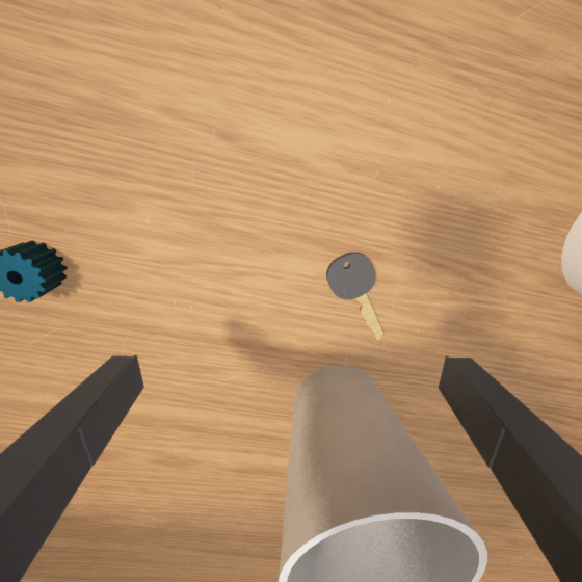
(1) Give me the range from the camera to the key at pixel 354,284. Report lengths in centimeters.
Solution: 16.5 centimetres.
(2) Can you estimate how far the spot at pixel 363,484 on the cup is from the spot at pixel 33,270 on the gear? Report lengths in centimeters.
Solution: 16.3 centimetres.
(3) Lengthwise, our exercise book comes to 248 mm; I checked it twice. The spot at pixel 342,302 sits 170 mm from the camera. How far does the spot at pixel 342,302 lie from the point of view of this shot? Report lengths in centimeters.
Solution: 17 centimetres.
